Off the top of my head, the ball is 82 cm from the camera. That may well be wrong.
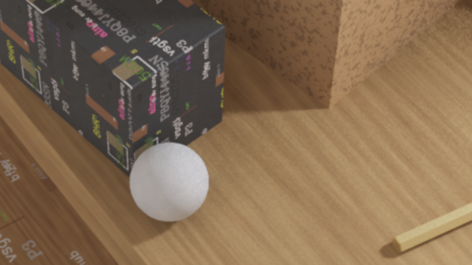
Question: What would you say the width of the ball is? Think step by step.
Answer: Distance from the camera ~ 69.2 cm
Endpoints: (141, 209), (196, 154)
Size in the image = sqrt((196 - 141)**2 + (209 - 154)**2) = 78 px
Focal length ~ 1390 px
Physical size = distance from the camera * size in the image / focal length = 69.2 * 78 / 1390 = 3.9 cm
